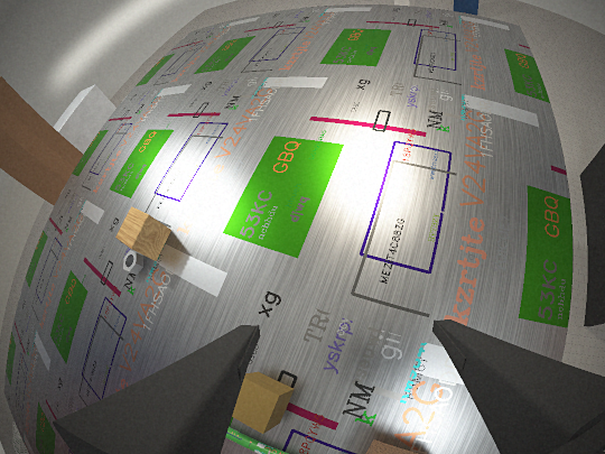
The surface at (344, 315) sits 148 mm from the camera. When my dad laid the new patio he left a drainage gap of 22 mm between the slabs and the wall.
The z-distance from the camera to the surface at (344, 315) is 148 mm.
